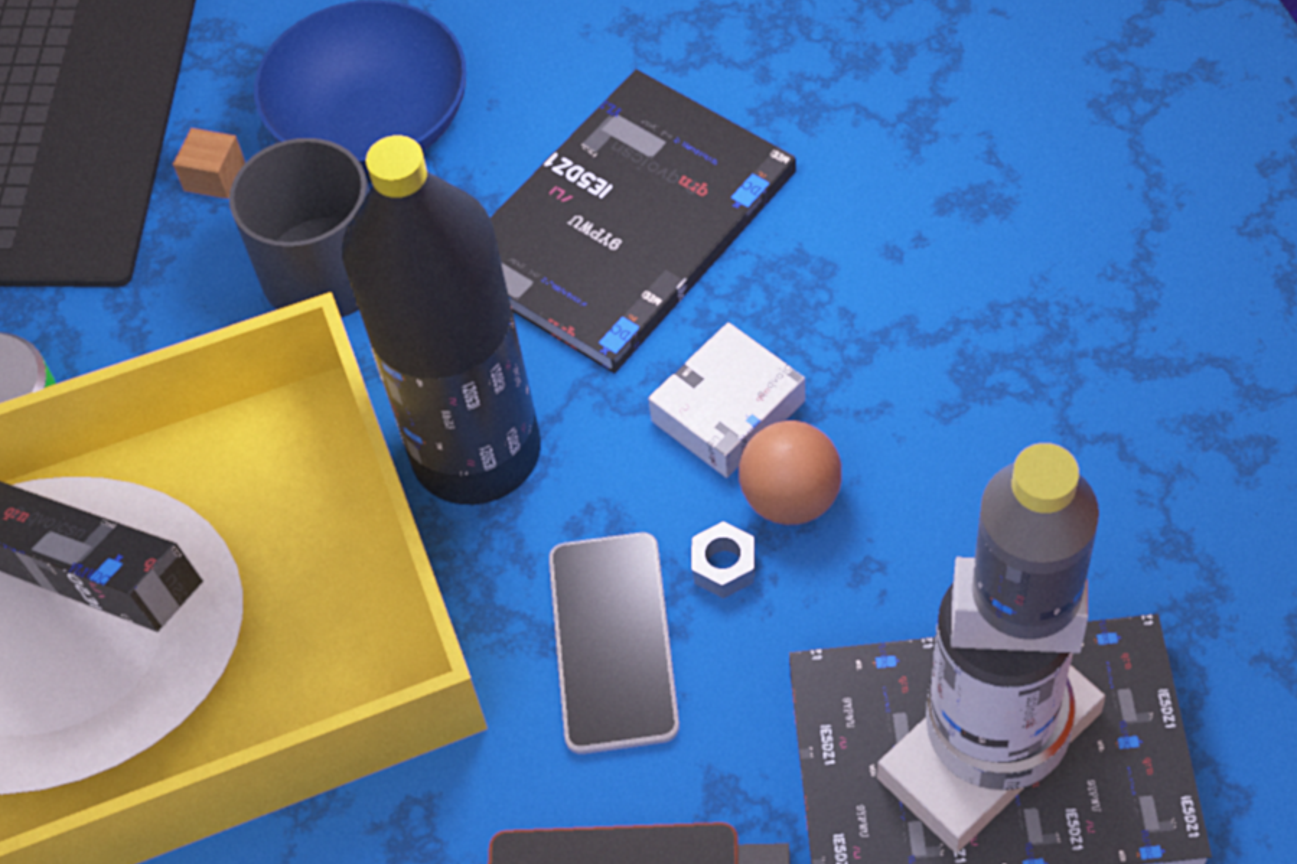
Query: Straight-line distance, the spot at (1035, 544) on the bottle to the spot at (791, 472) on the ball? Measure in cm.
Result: About 36.2 centimetres
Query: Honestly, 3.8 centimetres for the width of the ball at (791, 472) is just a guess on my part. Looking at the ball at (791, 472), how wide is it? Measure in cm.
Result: About 6.4 centimetres
